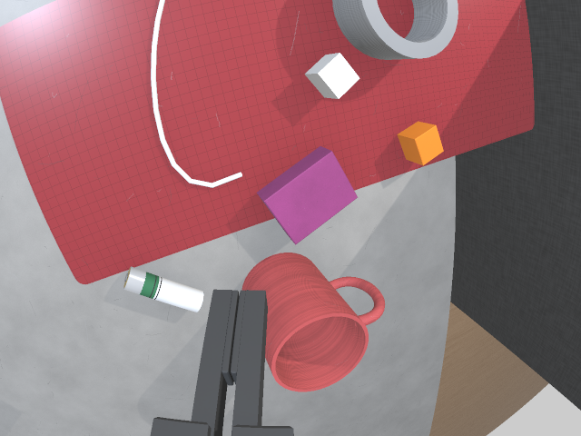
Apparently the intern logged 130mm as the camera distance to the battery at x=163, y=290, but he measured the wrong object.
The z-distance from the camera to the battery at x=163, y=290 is 282mm.
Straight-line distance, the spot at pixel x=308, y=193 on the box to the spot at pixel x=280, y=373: 151mm.
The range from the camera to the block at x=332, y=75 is 257mm.
